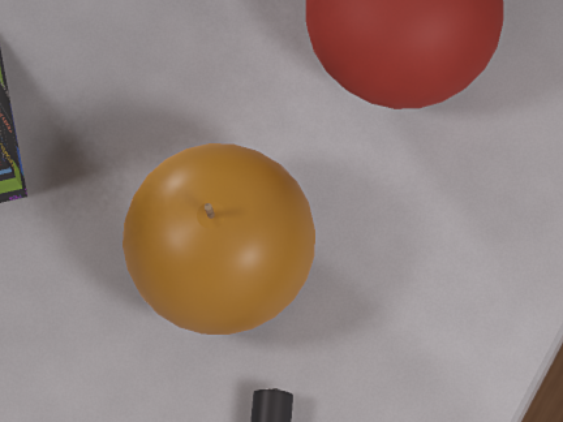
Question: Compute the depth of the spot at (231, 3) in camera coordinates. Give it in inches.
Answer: 32.3 inches

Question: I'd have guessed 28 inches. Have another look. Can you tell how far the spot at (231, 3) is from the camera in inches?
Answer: 32.3 inches

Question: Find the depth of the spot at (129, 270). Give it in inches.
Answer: 29.7 inches

